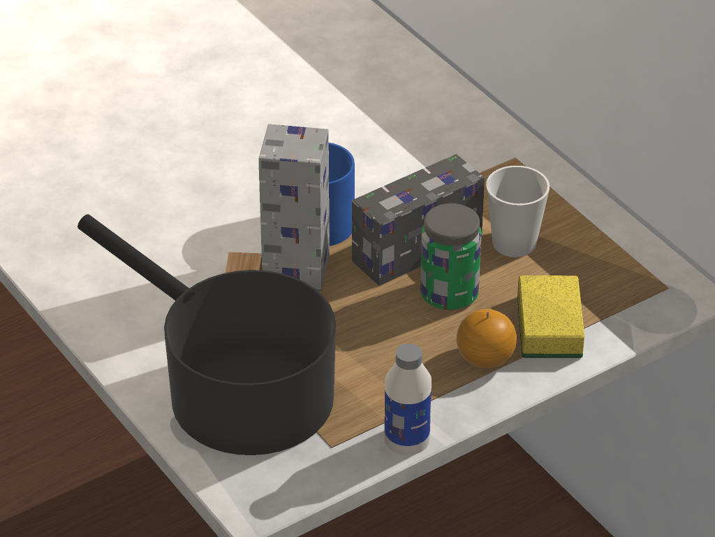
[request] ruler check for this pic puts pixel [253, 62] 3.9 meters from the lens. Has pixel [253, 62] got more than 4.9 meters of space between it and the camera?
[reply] no
